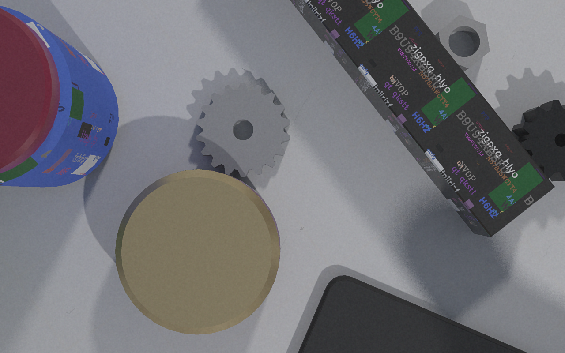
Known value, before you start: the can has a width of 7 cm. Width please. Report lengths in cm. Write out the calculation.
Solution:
Real span = 7.0 cm (from the question)
No estimate is needed, so the answer is 7.0 cm.
